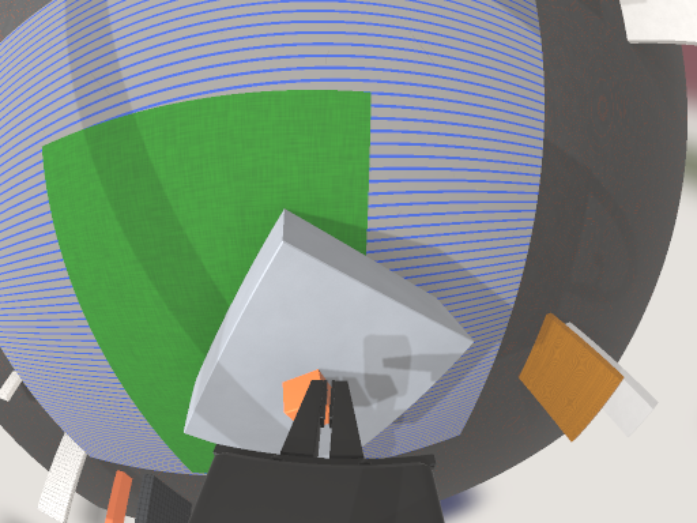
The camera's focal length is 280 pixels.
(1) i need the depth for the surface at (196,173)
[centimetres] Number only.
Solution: 17.4
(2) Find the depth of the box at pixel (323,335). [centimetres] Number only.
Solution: 16.6
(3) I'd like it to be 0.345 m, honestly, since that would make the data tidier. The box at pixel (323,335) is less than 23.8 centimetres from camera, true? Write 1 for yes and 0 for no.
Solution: 1
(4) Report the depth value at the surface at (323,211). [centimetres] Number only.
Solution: 20.7
